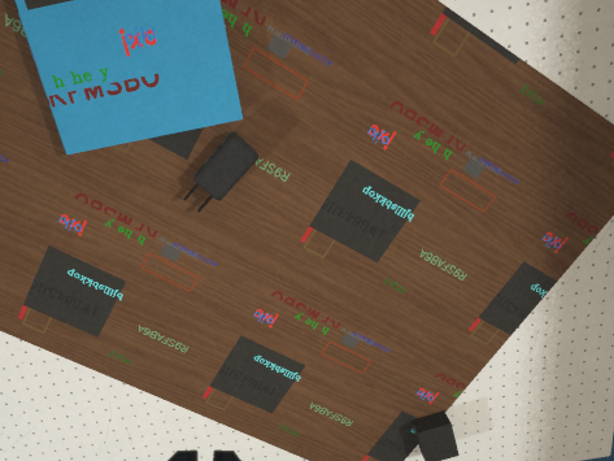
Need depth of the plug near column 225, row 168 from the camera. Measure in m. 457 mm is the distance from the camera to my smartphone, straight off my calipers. ~0.336 meters
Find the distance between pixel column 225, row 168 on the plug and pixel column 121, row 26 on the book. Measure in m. ~0.105 meters
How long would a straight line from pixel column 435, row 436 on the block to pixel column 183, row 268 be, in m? ~0.262 meters
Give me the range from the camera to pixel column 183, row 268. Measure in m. ~0.374 meters
